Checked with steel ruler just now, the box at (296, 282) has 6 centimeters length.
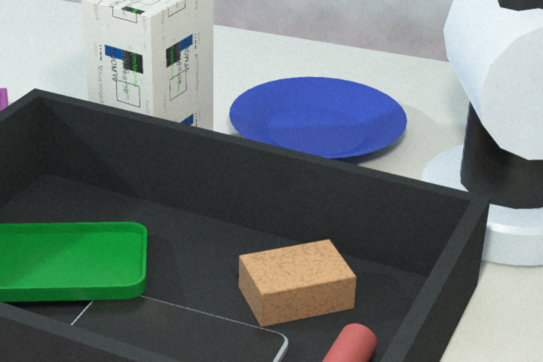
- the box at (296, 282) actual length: 6 centimeters
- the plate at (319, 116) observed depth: 78.5 centimeters
